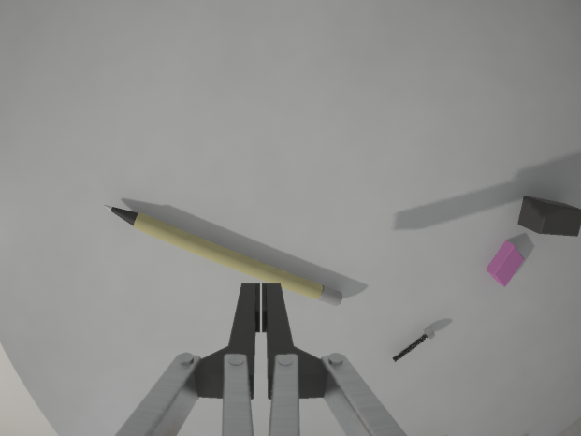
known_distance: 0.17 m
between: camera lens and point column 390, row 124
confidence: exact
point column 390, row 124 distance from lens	0.17 m
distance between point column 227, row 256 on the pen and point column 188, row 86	0.093 m
